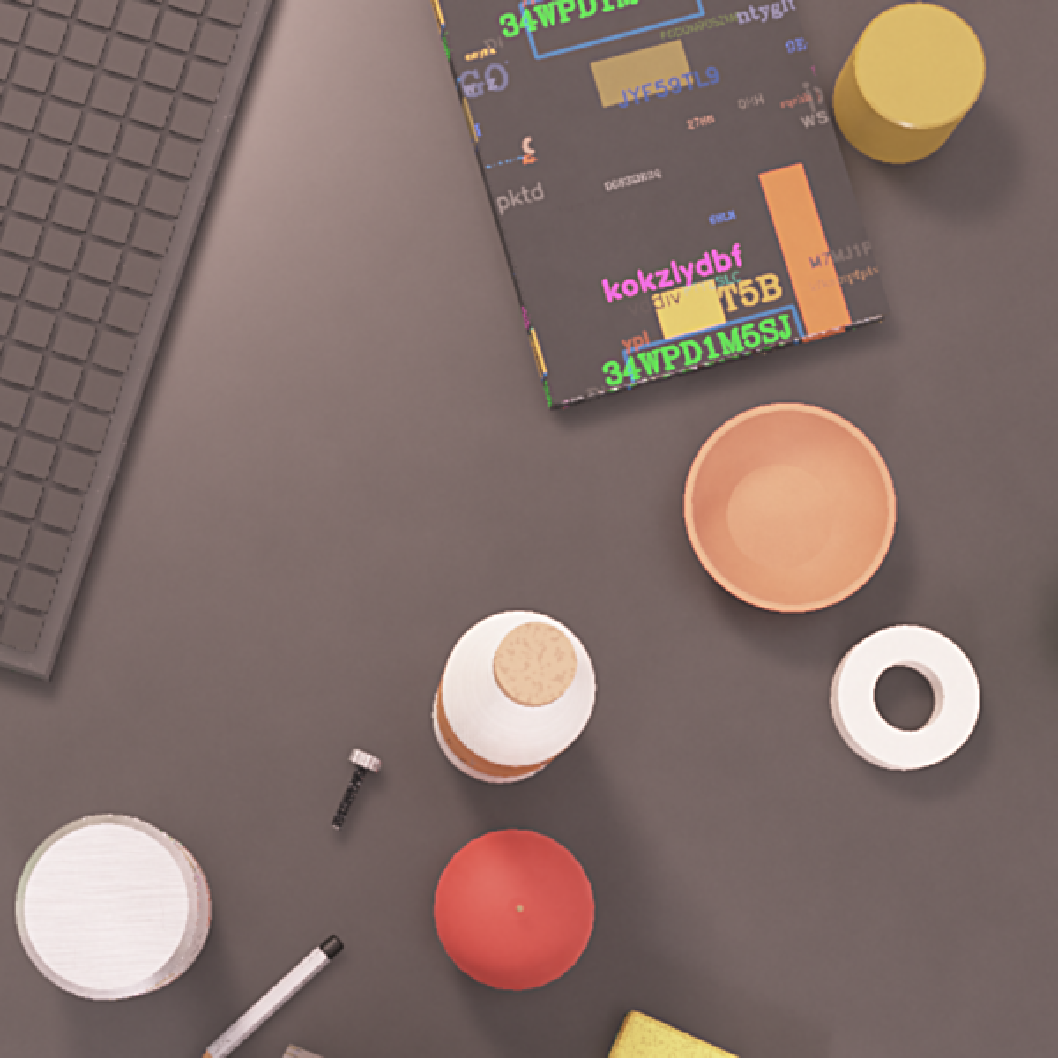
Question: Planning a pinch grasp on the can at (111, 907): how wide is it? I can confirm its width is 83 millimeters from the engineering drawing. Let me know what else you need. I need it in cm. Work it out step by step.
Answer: True span = 8.3 cm (given)
So the width is 8.3 cm.
